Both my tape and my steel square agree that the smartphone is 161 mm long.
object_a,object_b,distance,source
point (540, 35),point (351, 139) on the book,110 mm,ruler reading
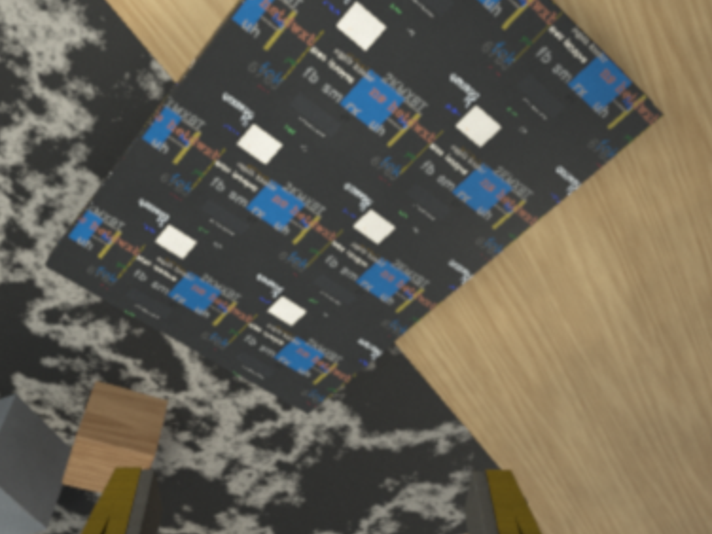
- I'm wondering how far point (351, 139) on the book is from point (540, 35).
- 110 mm
